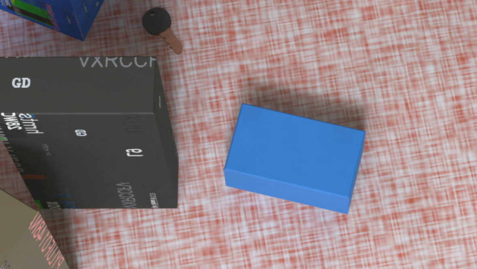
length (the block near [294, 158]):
0.087 m.
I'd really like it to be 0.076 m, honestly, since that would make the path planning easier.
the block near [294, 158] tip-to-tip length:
0.087 m.
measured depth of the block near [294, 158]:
1.025 m.
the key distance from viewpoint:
1.096 m.
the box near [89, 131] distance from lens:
0.907 m.
